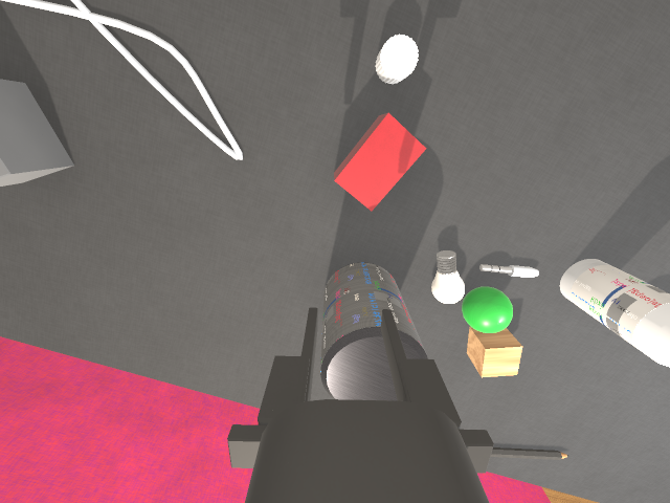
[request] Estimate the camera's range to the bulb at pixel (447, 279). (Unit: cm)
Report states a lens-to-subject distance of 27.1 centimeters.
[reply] 27.1 centimeters
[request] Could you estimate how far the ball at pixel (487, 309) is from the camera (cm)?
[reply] 26.7 centimeters
